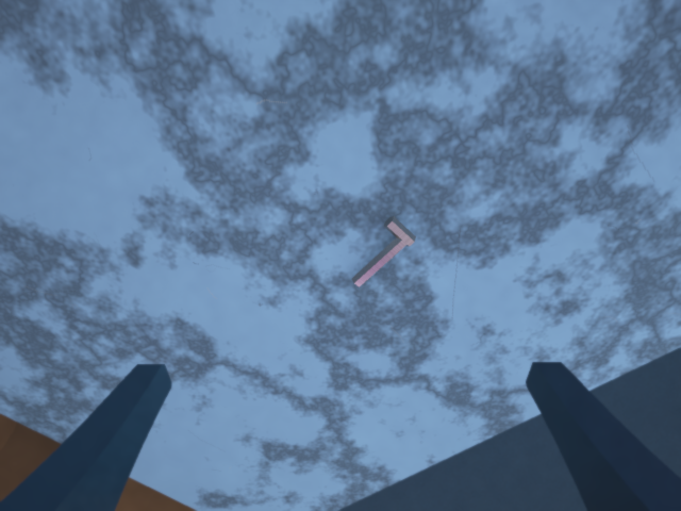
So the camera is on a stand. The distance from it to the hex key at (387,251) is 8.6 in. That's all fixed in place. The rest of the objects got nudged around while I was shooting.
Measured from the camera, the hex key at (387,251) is 8.6 in away.
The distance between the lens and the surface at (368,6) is 6.5 in.
